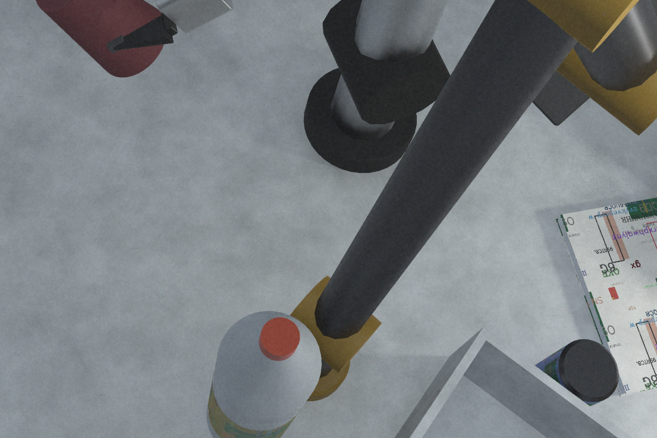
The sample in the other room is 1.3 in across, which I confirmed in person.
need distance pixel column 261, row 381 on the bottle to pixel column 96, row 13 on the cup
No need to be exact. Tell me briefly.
Straight line: 12 in.

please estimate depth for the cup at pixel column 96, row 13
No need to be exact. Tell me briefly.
Looks like 27 in.

